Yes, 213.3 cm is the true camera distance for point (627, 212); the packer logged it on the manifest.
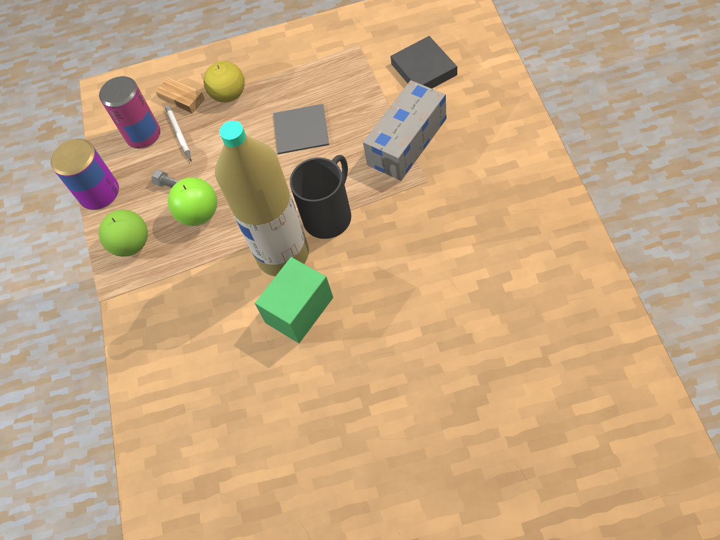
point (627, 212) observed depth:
213.3 cm
